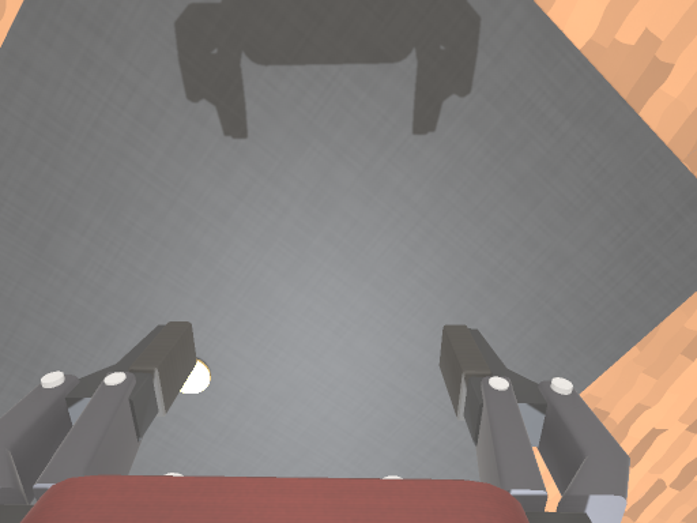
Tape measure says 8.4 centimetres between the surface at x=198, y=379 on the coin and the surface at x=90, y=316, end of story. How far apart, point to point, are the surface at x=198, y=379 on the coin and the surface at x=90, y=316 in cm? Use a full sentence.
Measured point to point, the surface at x=198, y=379 on the coin and the surface at x=90, y=316 are 8.4 centimetres apart.
